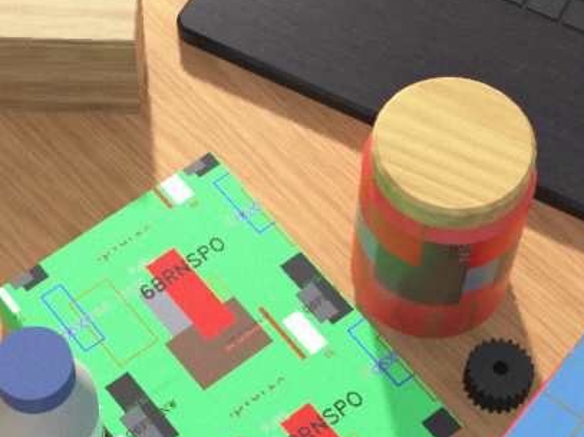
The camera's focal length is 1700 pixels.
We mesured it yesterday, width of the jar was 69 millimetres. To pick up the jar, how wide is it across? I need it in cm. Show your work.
True size ≈ 6.9 cm (given)
So the width is 6.9 cm.
